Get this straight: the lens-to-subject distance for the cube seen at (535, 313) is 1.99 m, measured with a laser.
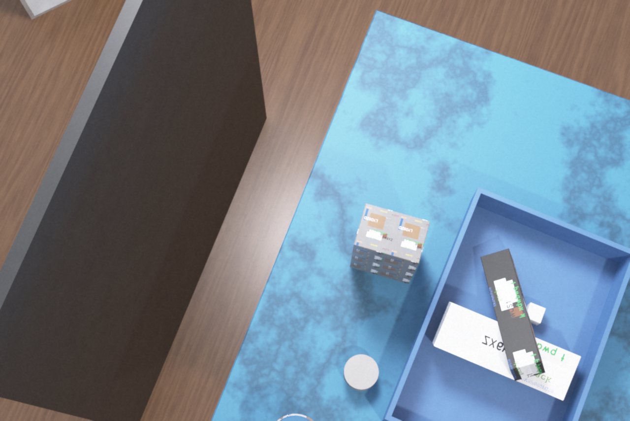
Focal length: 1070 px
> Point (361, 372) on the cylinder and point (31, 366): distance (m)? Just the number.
0.59
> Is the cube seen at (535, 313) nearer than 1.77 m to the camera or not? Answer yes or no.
no
